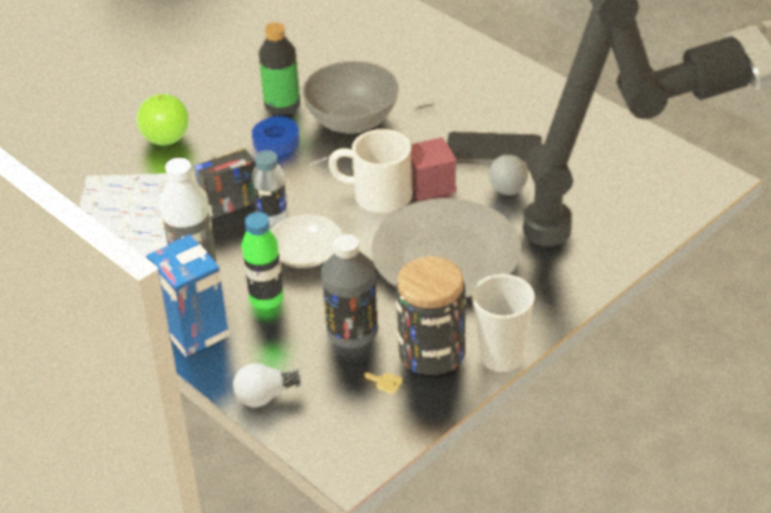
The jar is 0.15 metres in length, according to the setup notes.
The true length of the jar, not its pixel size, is 0.15 metres.
